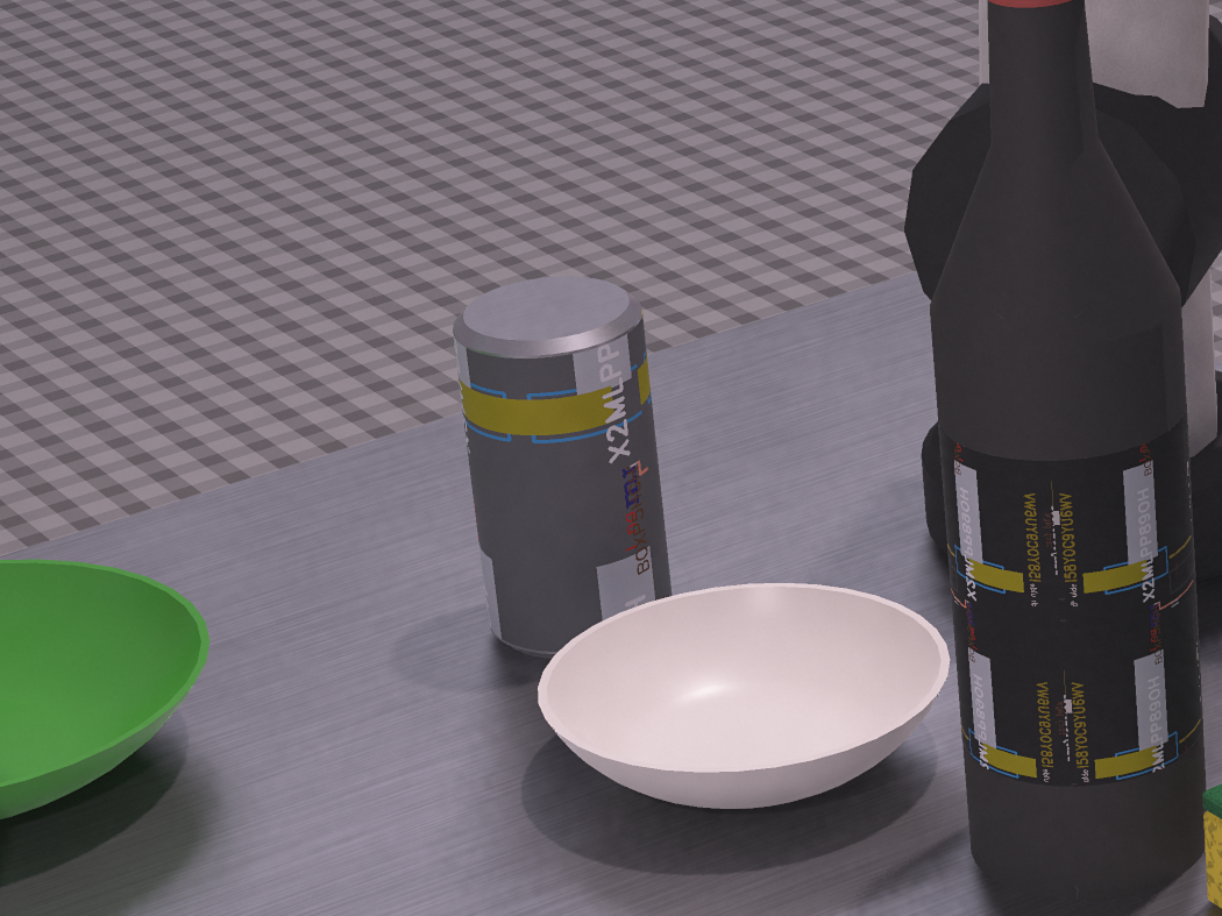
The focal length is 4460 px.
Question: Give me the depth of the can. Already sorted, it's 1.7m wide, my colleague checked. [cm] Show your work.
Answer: 1.7m can't be right, so I'll go by the picture.
Actual size ≈ 6.5 cm
Edge pixels: (471, 477), (656, 454)
Size in the image = √((656 − 471)² + (477 − 454)²) = 186 px
Distance from the camera = focal length × actual size / size in the image = 4460 × 6.5 / 186 = 155.9 cm
